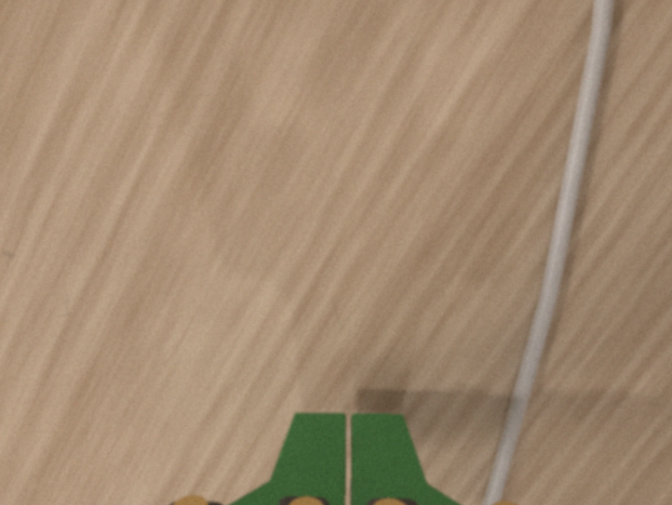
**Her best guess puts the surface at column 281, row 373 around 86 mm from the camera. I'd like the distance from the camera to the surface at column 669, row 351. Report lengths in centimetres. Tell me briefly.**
Estimated at 11.5 centimetres.

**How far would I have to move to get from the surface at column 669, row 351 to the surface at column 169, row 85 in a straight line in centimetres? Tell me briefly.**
Around 10.3 centimetres, point to point.

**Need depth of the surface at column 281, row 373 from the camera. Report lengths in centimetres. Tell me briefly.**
Around 12 centimetres.

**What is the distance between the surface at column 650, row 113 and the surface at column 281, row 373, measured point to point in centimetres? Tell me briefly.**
Looks like 8.1 centimetres.

